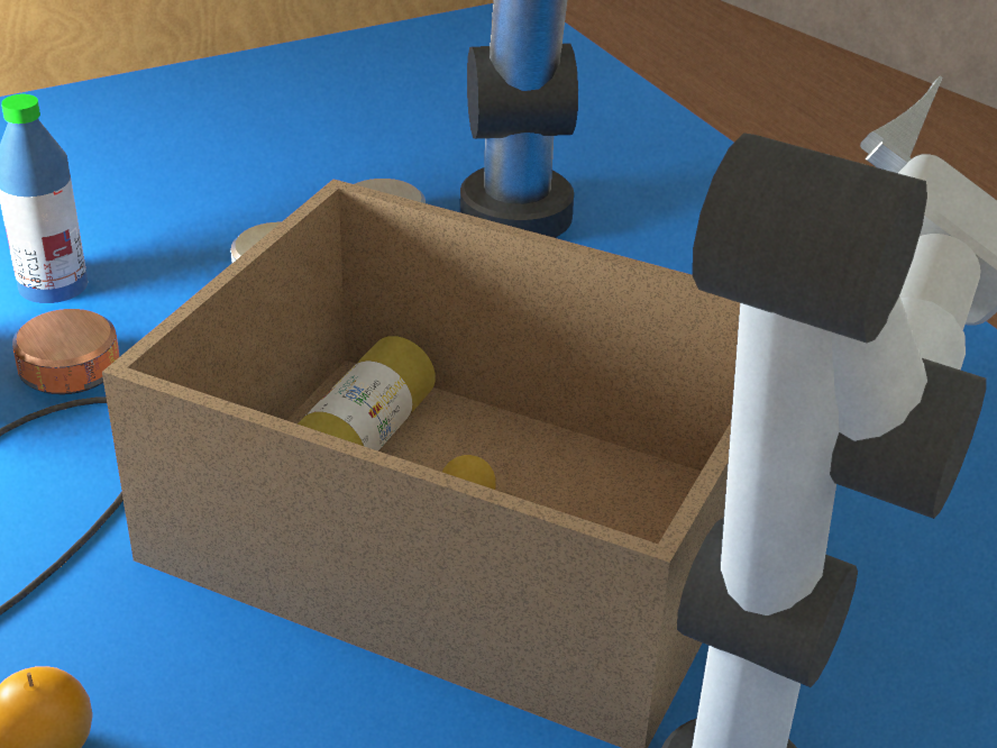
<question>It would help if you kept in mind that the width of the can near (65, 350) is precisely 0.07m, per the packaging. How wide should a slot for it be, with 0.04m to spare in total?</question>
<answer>0.11m</answer>
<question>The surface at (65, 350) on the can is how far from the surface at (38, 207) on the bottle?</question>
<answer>approx. 0.12m</answer>
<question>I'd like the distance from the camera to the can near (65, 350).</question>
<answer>approx. 1.06m</answer>
